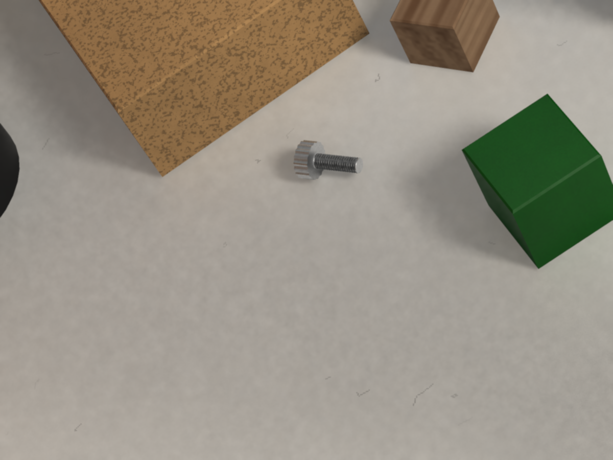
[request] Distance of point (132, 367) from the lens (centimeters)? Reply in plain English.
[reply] Looks like 72.3cm.
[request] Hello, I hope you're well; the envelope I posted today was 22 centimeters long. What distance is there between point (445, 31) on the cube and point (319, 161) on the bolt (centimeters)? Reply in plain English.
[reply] Approximately 6.7cm.
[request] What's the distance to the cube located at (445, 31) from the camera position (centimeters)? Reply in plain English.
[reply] Roughly 72.8cm from the viewpoint.
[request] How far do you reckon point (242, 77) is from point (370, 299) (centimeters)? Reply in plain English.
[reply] Around 10.9cm.
